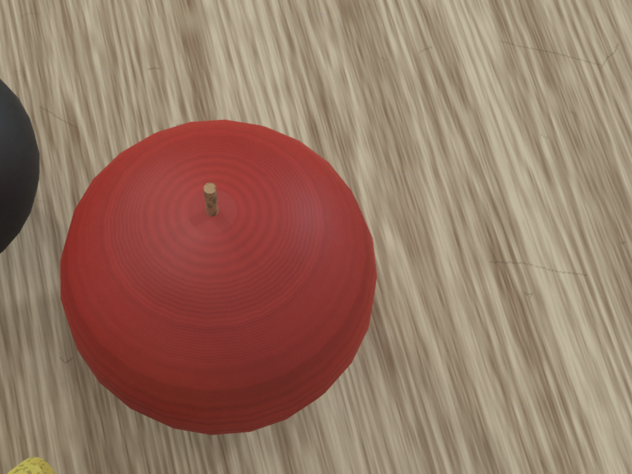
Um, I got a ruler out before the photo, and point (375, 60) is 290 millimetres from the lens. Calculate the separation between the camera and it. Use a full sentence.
Seen from the camera, point (375, 60) lies at a depth of 290 millimetres.
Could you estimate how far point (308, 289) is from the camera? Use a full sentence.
In camera coordinates, point (308, 289) has a depth of 221 millimetres.
